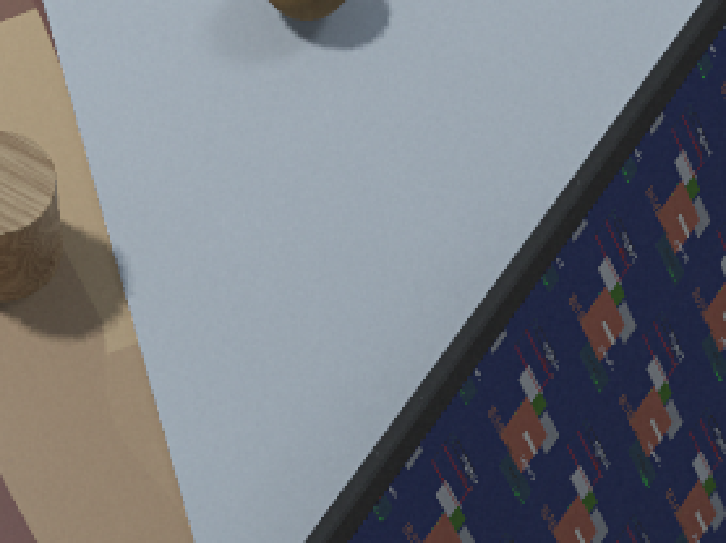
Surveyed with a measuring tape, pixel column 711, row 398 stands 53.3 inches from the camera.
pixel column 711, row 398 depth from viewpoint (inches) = 53.3
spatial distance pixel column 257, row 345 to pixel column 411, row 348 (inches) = 2.9
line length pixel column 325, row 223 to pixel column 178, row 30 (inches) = 5.3
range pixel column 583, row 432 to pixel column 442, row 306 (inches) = 9.1
